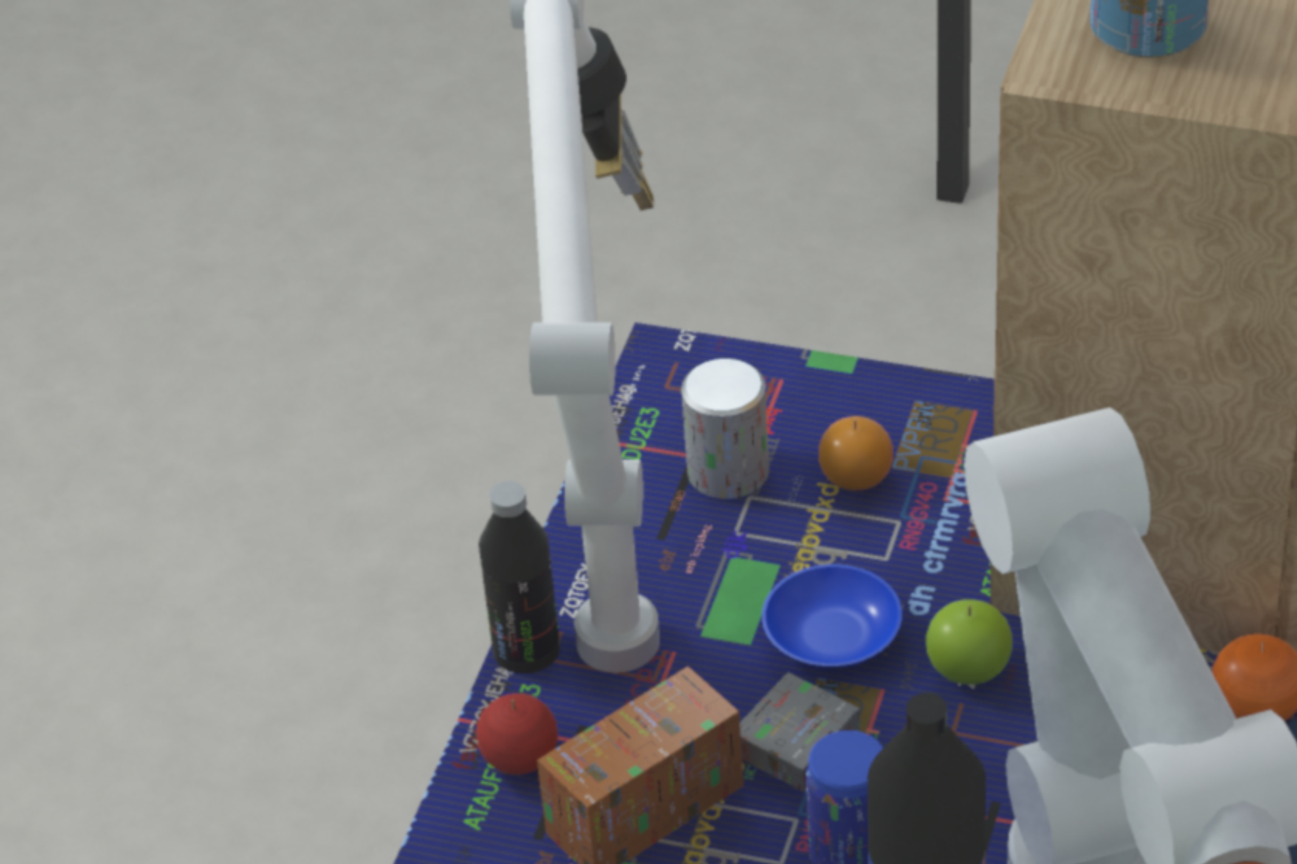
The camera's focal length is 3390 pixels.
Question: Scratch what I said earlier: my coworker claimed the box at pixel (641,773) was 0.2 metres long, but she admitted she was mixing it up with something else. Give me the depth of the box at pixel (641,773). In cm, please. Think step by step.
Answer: Physical span ~ 18.6 cm
Opposite edges: (546, 833), (736, 711)
Apparent span = sqrt((736 - 546)**2 + (833 - 711)**2) = 226 px
Depth = focal length * physical span / apparent span = 3390 * 18.6 / 226 = 279.0 cm
